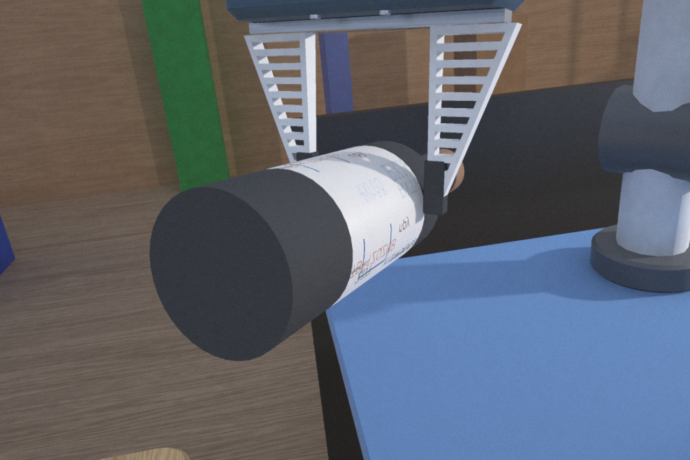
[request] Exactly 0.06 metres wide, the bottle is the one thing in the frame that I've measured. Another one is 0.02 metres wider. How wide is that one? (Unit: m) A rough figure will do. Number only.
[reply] 0.08
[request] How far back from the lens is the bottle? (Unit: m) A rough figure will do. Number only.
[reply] 0.18
